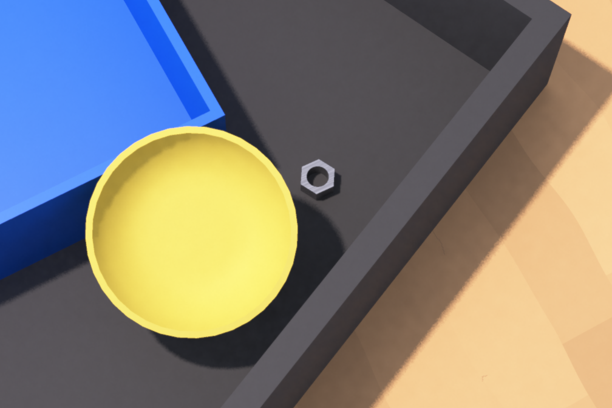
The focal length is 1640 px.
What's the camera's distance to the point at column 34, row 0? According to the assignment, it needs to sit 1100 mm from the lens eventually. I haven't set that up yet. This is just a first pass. ~841 mm
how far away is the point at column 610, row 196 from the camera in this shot ~813 mm
